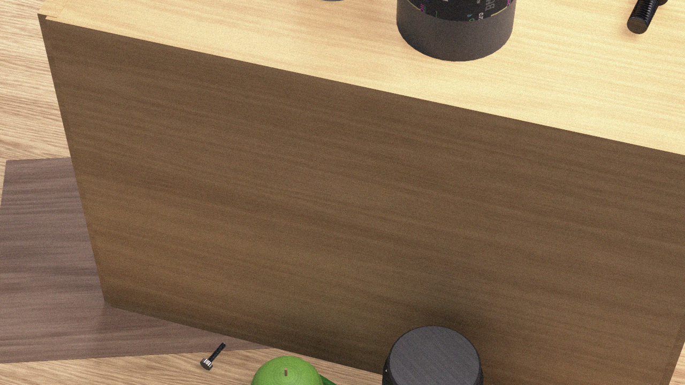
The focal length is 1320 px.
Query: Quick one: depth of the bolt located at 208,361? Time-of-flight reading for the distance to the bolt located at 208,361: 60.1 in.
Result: 60.1 in.
